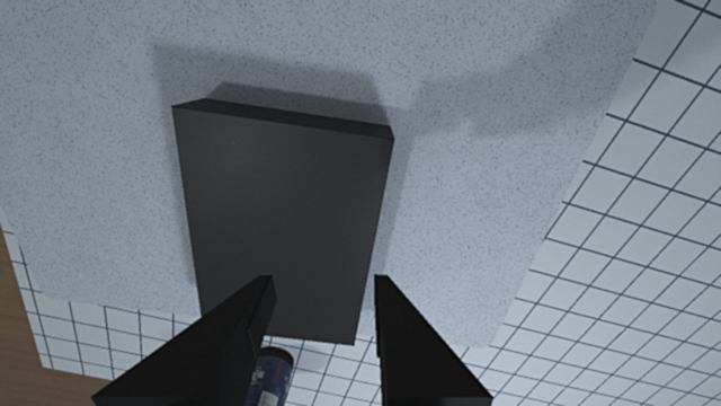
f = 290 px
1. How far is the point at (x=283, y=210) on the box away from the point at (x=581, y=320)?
41 cm
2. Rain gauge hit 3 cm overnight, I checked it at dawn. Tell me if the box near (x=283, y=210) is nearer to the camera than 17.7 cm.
no
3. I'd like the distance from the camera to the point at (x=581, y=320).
38.6 cm
